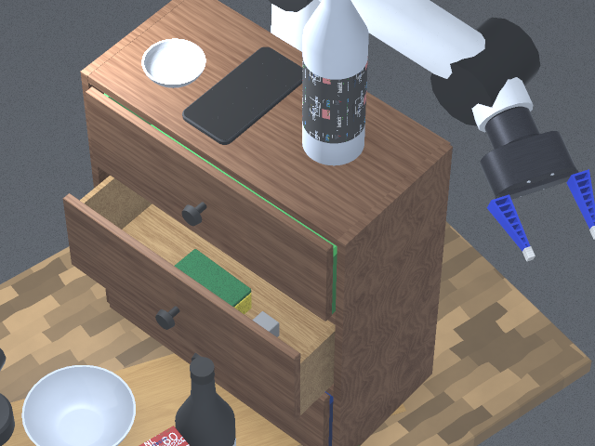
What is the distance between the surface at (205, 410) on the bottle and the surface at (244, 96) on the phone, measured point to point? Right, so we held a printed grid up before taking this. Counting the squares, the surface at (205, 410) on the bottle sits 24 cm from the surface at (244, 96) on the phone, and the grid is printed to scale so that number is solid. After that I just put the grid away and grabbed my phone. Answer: 24 cm
